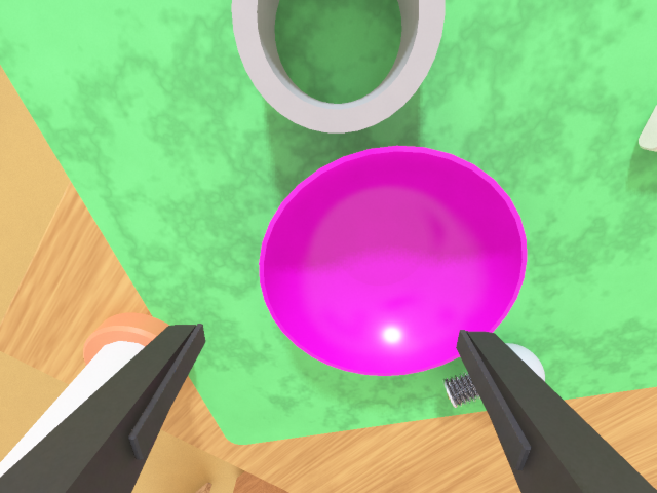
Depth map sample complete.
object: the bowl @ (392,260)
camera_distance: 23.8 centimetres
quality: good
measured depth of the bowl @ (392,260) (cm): 23.8
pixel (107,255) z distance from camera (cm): 24.8
